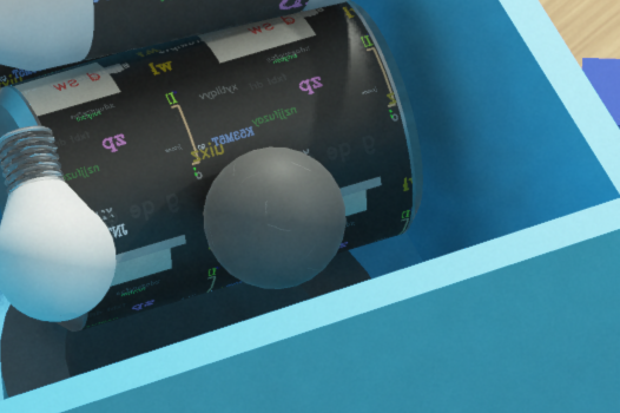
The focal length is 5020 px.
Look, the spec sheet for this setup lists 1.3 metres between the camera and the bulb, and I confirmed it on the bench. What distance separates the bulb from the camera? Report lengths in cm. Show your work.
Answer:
Distance from the camera ≈ 130.0 cm (from the question)
Answer: 130.0 cm
